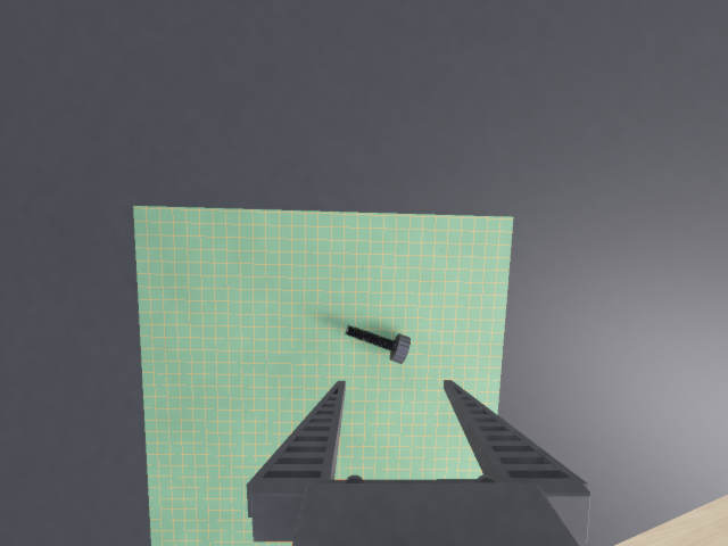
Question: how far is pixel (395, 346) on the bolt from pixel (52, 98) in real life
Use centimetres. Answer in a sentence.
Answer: The direct distance between pixel (395, 346) on the bolt and pixel (52, 98) works out to 27.6 centimetres.

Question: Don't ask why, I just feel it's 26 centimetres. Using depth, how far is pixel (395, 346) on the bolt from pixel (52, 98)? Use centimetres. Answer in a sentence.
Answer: In the real scene, pixel (395, 346) on the bolt and pixel (52, 98) are separated by 27.6 centimetres, point to point.

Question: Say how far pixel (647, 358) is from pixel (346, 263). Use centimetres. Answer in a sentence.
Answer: The direct distance between pixel (647, 358) and pixel (346, 263) works out to 23.1 centimetres.

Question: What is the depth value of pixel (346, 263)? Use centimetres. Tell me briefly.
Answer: The z-distance from the camera to pixel (346, 263) is 23.2 centimetres.

